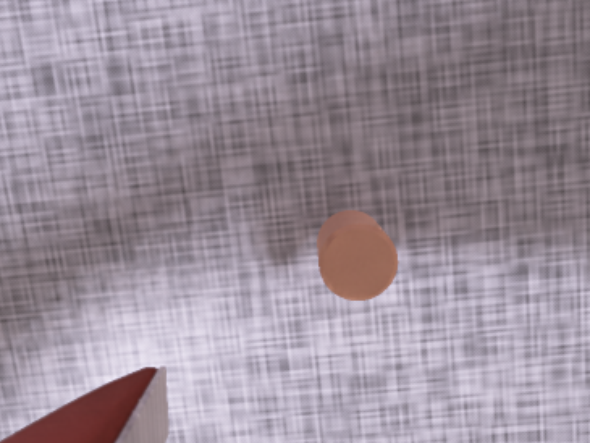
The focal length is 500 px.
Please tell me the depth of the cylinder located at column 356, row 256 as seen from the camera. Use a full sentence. The distance between the lens and the cylinder located at column 356, row 256 is 14.4 cm.
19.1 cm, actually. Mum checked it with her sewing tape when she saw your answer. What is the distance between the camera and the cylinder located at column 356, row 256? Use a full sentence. The cylinder located at column 356, row 256 has a depth from the camera of 19.1 cm.
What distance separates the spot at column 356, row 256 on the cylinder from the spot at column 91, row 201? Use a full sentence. From the spot at column 356, row 256 on the cylinder to the spot at column 91, row 201 it is 12.5 cm.
